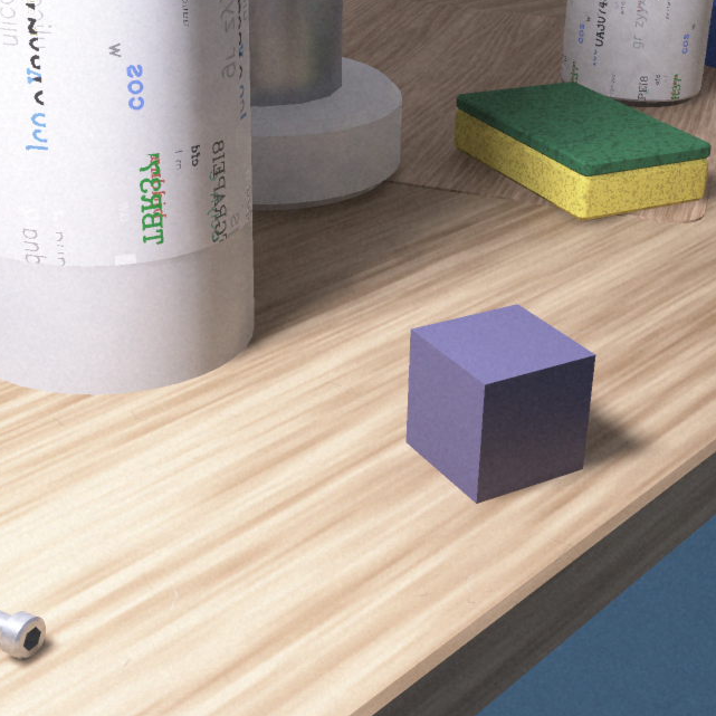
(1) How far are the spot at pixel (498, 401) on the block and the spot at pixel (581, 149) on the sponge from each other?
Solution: 21.9 cm.
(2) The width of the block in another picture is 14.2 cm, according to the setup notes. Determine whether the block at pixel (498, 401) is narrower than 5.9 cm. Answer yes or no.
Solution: Yes.
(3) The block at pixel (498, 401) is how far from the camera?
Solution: 33 cm.
